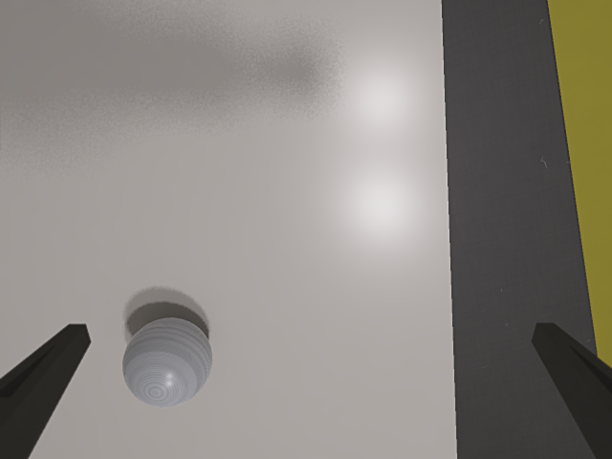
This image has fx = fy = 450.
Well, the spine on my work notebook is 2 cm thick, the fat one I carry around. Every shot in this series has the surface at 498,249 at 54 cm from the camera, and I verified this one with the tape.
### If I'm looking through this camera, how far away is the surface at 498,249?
54 cm

